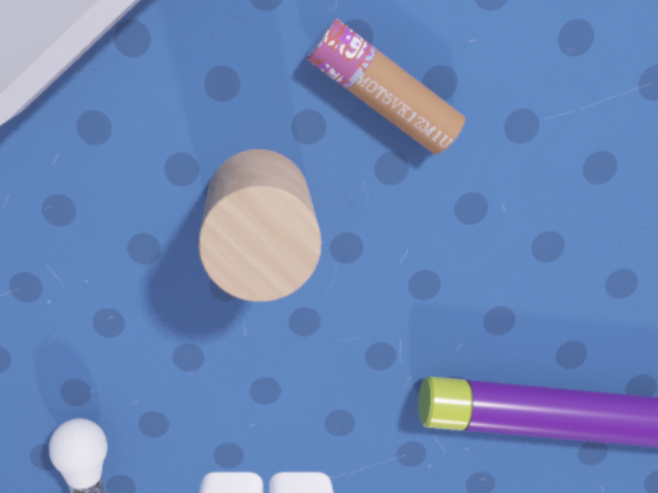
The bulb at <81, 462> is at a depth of 26.1cm.
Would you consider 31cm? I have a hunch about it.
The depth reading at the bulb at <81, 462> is 26.1cm.
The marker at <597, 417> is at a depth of 27.7cm.
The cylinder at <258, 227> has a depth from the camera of 21.2cm.
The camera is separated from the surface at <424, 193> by 26.2cm.
